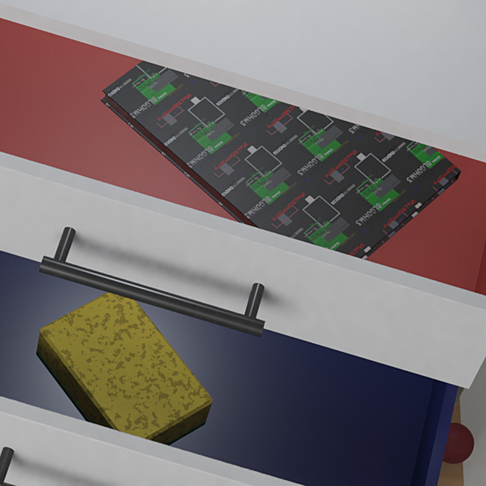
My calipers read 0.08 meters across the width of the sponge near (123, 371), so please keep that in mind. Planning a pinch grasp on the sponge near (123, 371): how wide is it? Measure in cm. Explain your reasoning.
Actual size = 8.0 cm (as stated)
No estimate is needed, so the answer is 8.0 cm.
